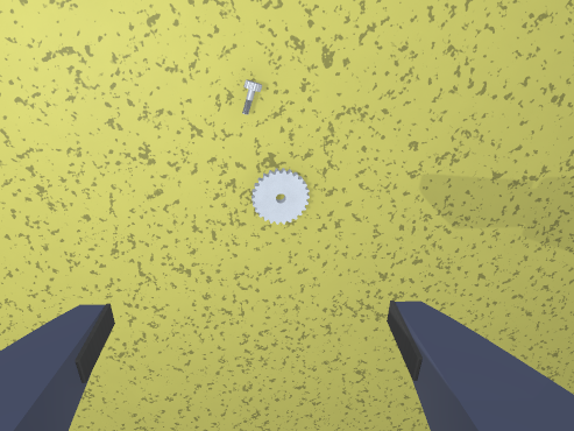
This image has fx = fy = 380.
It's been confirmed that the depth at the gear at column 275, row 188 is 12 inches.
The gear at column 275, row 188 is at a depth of 12 inches.
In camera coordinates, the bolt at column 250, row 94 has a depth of 10.7 inches.
